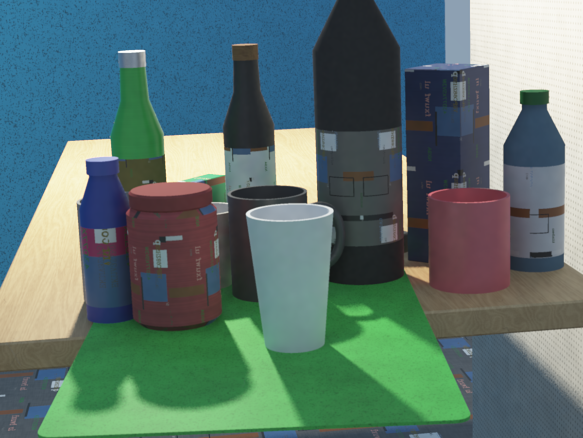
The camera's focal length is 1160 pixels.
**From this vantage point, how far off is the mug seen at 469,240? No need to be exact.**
111cm

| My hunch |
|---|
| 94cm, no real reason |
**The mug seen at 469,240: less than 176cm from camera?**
Yes

